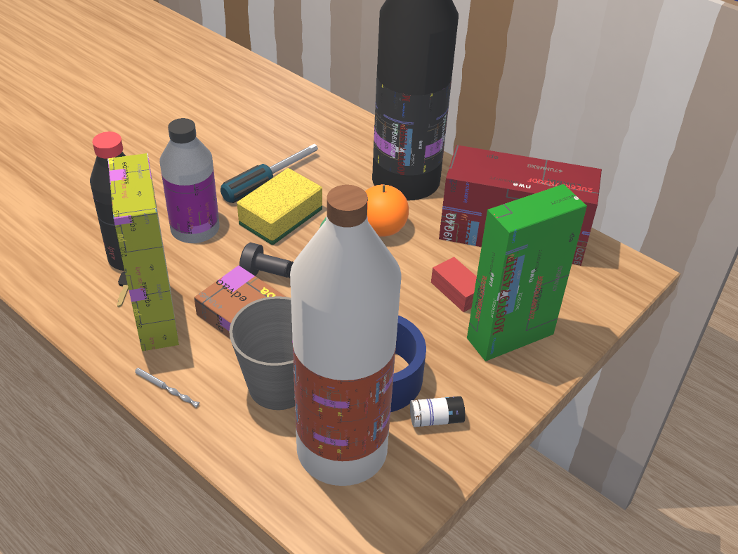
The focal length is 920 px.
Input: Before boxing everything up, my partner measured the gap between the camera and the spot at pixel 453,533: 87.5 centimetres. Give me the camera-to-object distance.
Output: It's 87.5 centimetres.
